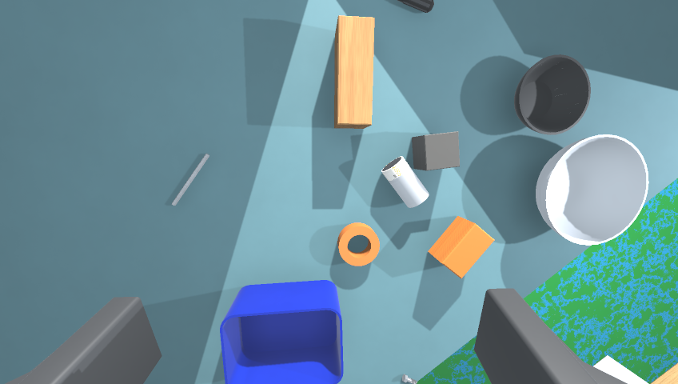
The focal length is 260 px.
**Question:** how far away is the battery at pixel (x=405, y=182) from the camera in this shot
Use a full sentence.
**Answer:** Measured from the camera, the battery at pixel (x=405, y=182) is 332 mm away.

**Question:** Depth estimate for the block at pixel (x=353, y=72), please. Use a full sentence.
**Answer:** The camera depth at the block at pixel (x=353, y=72) is 290 mm.

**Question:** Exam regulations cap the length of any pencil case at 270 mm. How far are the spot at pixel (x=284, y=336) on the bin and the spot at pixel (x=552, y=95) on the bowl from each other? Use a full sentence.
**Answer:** The vector from the spot at pixel (x=284, y=336) on the bin to the spot at pixel (x=552, y=95) on the bowl has a length of 503 mm.

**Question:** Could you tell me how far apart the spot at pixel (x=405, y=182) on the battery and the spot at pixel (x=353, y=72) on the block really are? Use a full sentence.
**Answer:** The spot at pixel (x=405, y=182) on the battery and the spot at pixel (x=353, y=72) on the block are 144 mm apart.

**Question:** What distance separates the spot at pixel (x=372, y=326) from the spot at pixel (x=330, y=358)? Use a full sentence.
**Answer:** Measured point to point, the spot at pixel (x=372, y=326) and the spot at pixel (x=330, y=358) are 73 mm apart.

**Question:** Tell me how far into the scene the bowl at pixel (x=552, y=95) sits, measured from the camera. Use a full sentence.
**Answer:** The z-distance from the camera to the bowl at pixel (x=552, y=95) is 362 mm.

